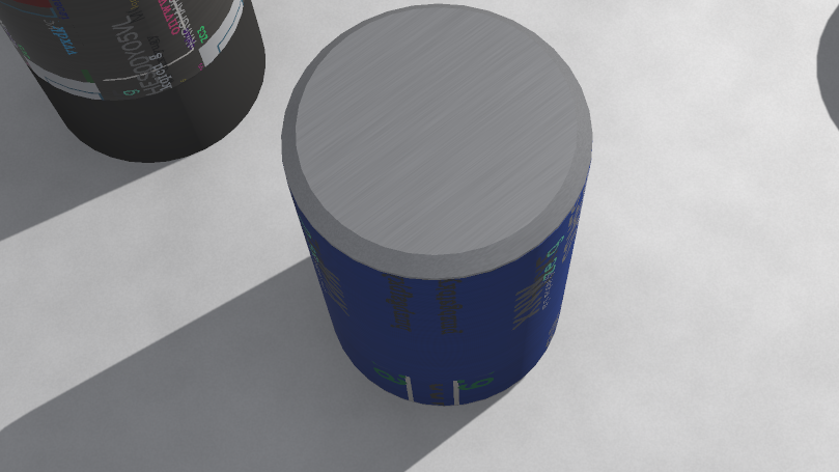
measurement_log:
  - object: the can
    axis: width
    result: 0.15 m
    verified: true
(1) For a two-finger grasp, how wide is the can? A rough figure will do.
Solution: 0.15 m
